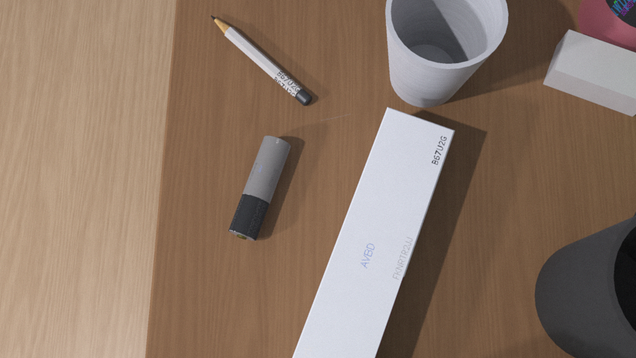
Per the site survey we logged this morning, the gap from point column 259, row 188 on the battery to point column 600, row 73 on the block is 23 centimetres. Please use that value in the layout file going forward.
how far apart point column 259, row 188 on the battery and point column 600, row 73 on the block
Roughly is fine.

23 centimetres

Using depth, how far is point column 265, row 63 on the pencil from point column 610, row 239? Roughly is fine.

about 24 centimetres

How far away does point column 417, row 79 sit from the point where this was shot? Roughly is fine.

about 37 centimetres

